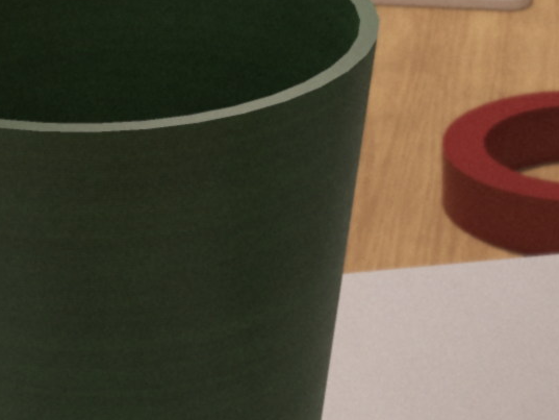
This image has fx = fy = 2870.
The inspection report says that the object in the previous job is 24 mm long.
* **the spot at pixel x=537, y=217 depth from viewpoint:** 1054 mm
